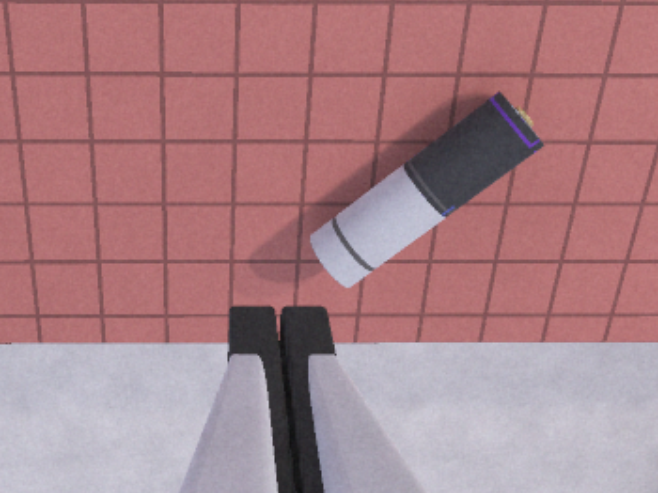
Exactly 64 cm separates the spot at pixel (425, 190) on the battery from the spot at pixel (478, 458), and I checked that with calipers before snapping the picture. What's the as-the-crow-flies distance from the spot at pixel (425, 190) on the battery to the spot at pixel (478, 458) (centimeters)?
64 cm.

